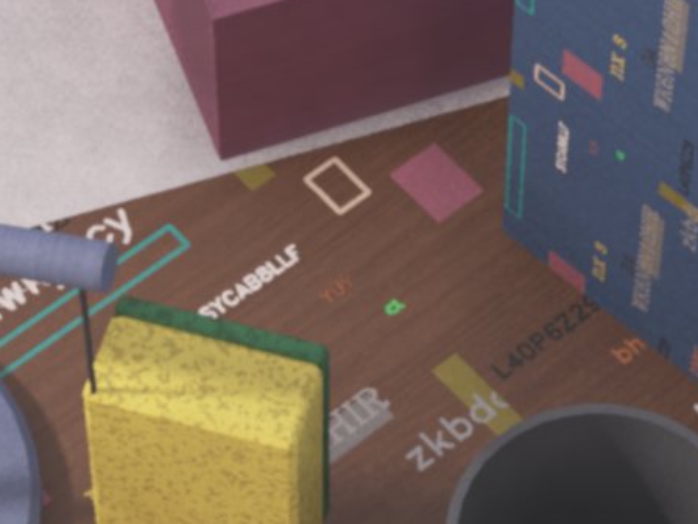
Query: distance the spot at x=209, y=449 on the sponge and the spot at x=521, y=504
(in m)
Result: 0.091 m
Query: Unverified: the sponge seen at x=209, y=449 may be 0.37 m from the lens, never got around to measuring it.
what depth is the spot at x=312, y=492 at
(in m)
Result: 1.106 m
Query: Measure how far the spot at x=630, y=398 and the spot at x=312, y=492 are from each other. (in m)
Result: 0.136 m
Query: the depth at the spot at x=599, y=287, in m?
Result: 1.21 m
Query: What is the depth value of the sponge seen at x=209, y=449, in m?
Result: 1.07 m
